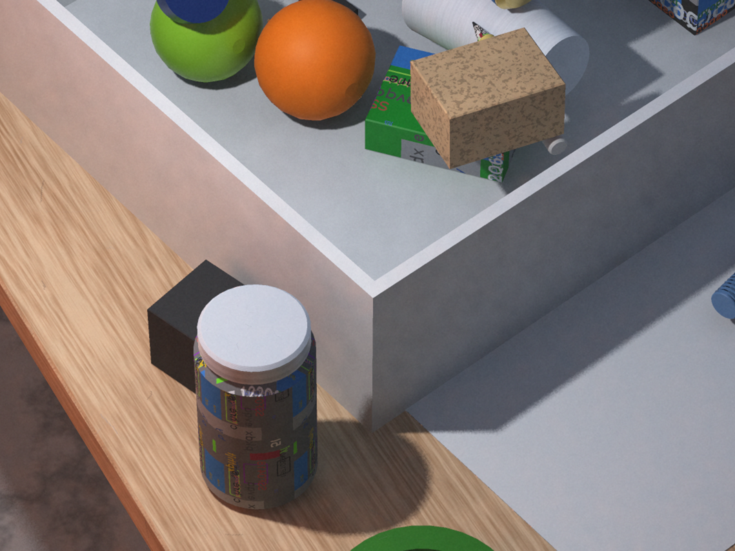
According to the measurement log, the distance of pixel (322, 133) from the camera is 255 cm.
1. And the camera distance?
255 cm
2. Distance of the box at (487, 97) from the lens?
approximately 237 cm
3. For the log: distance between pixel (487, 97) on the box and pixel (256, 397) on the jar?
approximately 31 cm
